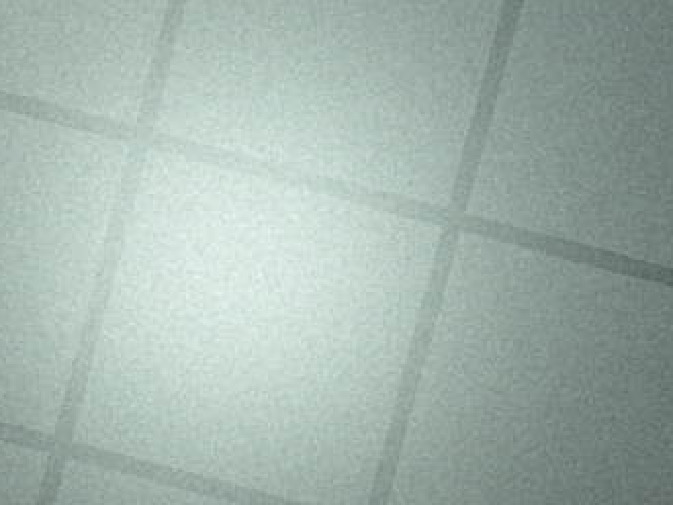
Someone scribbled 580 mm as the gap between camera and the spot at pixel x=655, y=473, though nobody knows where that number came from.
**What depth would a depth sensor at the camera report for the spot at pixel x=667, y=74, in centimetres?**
Roughly 11.7 centimeters

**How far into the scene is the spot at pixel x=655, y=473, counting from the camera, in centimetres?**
Roughly 12 centimeters

